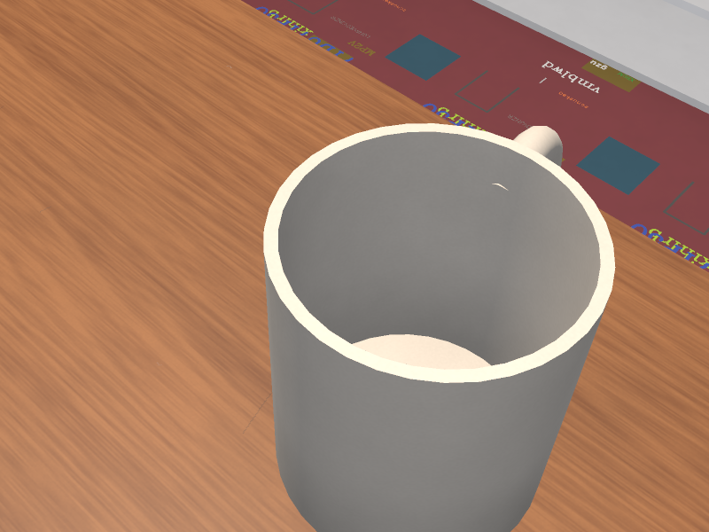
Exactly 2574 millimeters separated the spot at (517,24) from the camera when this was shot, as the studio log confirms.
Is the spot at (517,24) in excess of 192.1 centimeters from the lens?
Yes

